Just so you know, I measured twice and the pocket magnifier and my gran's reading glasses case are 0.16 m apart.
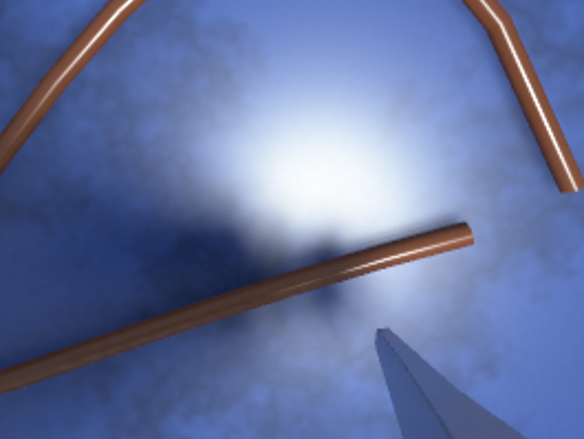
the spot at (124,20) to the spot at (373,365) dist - 0.108 m
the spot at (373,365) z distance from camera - 0.184 m
